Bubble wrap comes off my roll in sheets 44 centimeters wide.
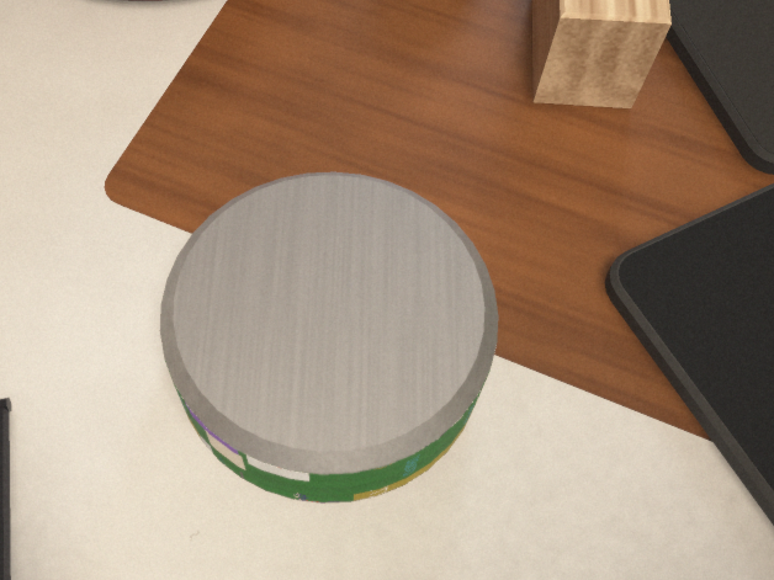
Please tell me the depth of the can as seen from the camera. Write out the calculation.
True size: about 8.3 cm
Opposite edges: (171, 269), (476, 399)
Size in the image = sqrt((476 - 171)^2 + (399 - 269)^2) = 332 px
Focal length: about 860 px
Depth = focal length * true size / size in the image = 860 * 8.3 / 332 = 21.5 cm
